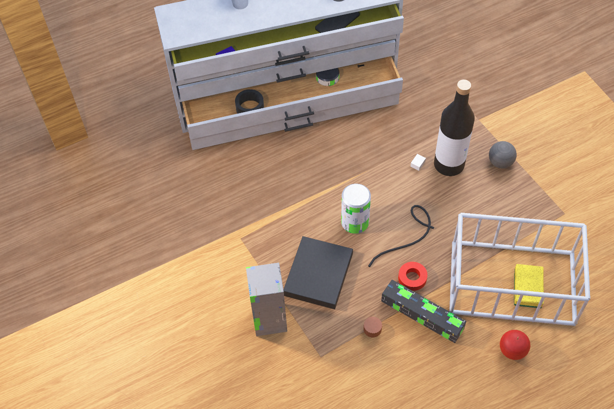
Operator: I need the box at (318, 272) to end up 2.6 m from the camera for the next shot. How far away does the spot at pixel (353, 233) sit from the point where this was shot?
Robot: 2.17 m
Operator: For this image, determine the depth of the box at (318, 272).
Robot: 2.1 m
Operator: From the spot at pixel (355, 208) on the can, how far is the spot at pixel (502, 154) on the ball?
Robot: 0.41 m
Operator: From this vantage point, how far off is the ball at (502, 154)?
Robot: 2.22 m
